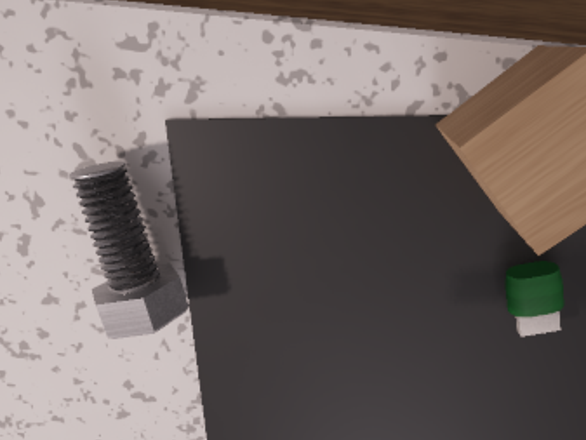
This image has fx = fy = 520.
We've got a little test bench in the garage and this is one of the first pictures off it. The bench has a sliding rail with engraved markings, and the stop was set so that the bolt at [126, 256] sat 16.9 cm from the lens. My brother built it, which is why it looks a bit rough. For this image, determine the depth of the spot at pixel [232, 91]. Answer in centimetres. The depth of the spot at pixel [232, 91] is 17.1 cm.
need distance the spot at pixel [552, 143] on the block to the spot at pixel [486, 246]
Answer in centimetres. Measured in 3D, the distance from the spot at pixel [552, 143] on the block to the spot at pixel [486, 246] is 5.7 cm.
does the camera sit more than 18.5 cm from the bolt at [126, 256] No.
